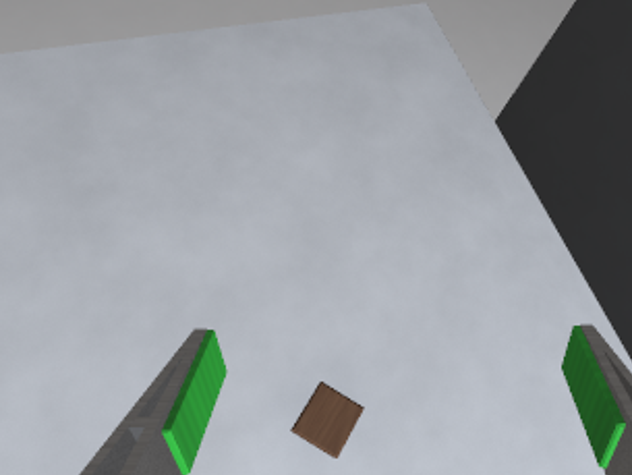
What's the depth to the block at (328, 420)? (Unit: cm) 29 centimetres
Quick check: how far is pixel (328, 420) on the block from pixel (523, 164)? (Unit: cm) 67 centimetres
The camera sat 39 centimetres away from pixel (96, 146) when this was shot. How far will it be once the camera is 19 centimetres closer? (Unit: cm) 20 centimetres
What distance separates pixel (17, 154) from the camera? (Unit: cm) 38 centimetres
